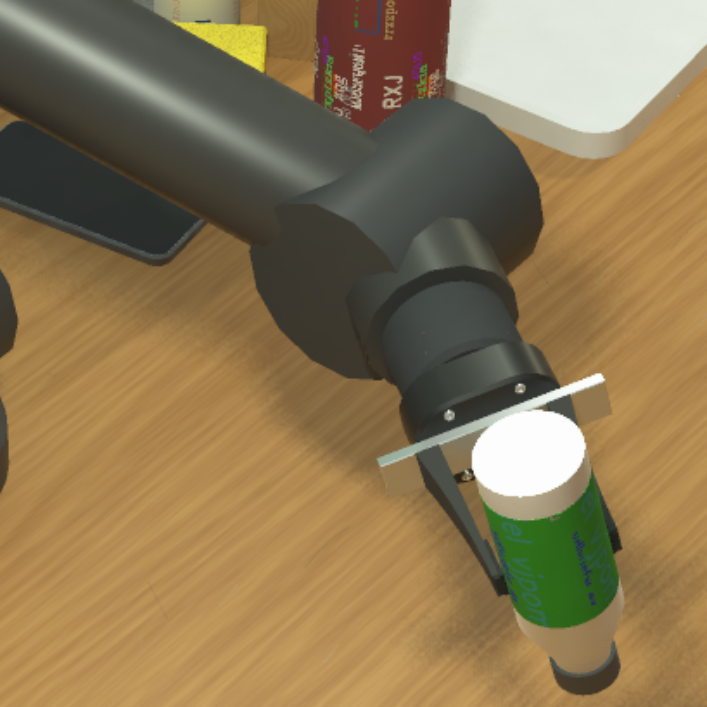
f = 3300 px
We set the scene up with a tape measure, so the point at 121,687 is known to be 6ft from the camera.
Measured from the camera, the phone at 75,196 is 7ft away.
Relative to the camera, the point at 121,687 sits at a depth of 6ft.
